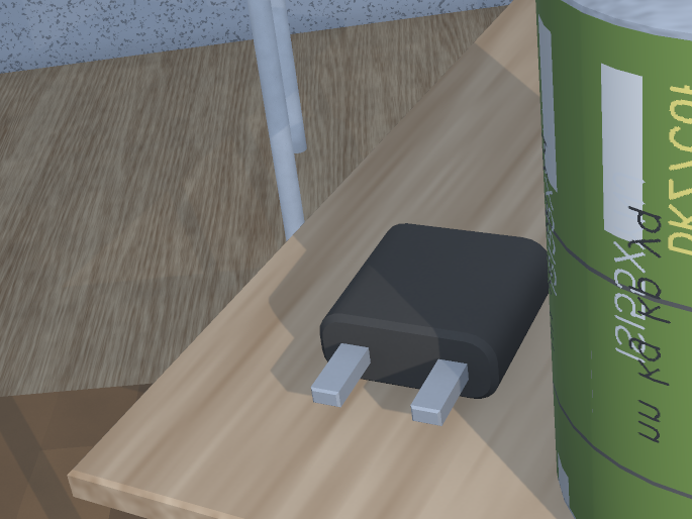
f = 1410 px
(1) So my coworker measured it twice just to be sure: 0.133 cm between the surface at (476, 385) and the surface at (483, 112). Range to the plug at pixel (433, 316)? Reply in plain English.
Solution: Looks like 0.293 metres.
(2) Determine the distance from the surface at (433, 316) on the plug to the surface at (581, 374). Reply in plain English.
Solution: Roughly 0.063 metres.
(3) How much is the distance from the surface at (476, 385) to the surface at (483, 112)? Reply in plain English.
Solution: It looks closer to 0.133 metres, so I'd double-check that 0.133 cm.
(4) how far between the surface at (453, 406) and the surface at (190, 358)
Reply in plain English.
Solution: About 0.068 metres, straight-line.
